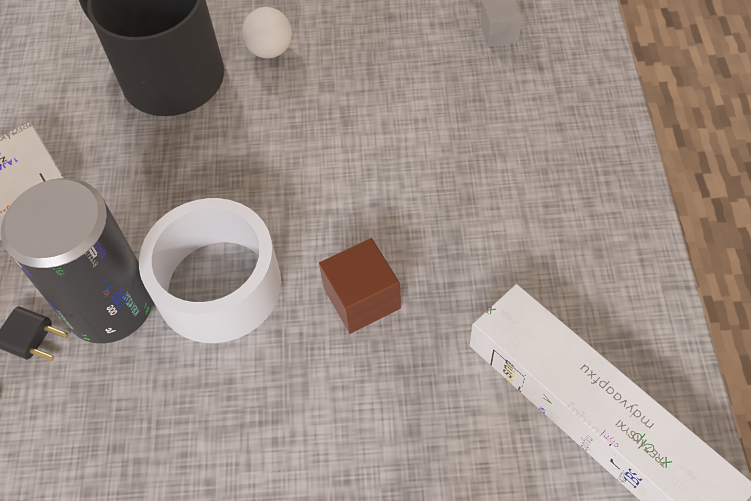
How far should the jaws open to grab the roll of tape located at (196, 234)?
0.091 meters
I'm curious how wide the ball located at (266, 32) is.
0.042 meters
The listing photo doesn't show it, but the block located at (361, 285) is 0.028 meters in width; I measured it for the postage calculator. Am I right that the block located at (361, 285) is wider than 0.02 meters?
yes
